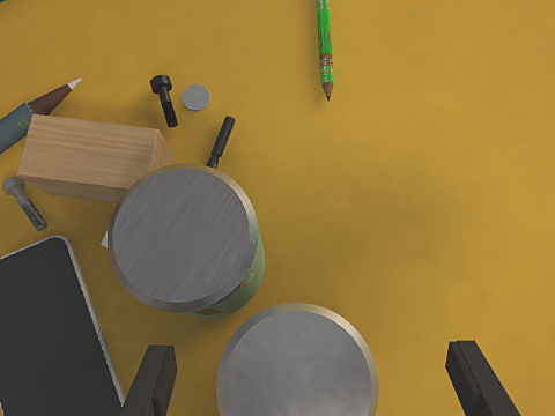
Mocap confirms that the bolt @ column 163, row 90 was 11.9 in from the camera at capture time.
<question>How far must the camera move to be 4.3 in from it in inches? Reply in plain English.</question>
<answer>That would be 7.6 in.</answer>
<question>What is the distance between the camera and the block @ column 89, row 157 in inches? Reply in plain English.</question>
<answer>That's 10.2 in.</answer>
